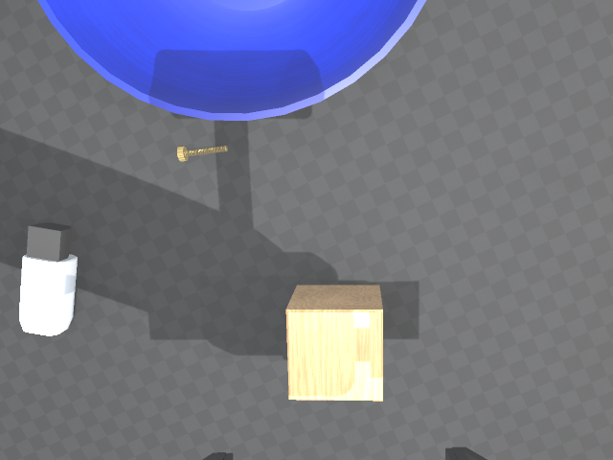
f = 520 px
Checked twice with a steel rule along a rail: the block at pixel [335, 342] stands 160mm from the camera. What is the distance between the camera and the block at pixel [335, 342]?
160mm

